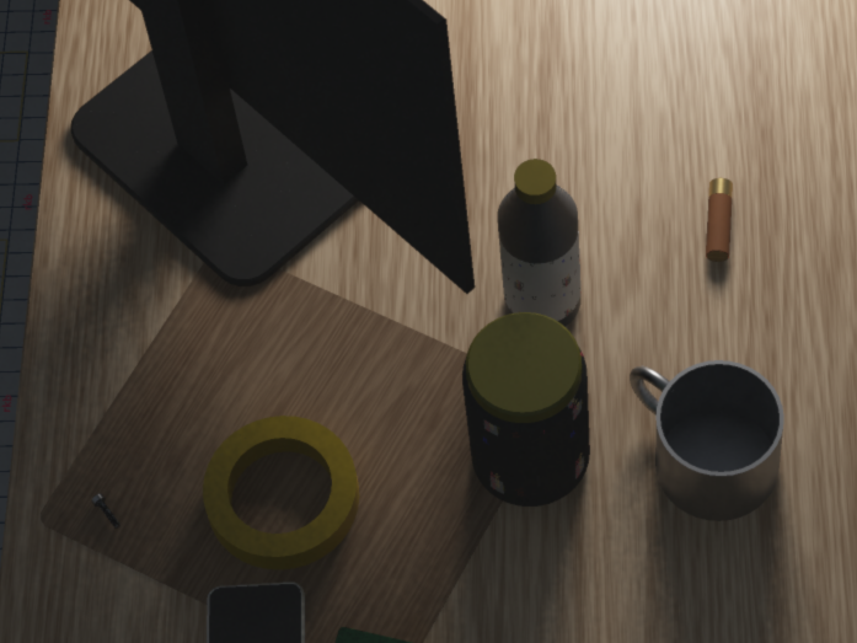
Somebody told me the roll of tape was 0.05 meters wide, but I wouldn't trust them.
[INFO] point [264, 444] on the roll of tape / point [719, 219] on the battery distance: 0.39 meters.
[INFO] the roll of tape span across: 0.11 meters.
